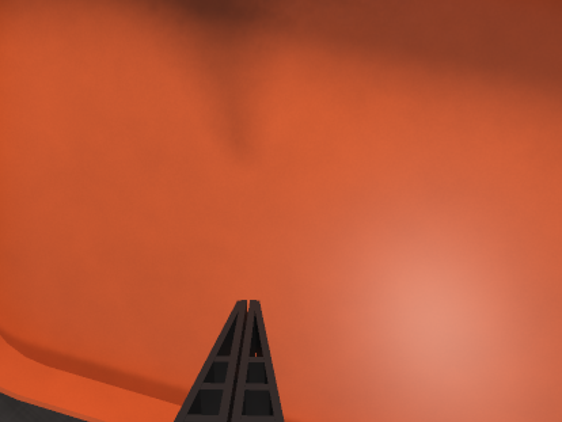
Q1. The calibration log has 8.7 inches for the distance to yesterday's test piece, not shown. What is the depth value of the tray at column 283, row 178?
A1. 6.3 inches

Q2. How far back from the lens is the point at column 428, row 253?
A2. 6.3 inches

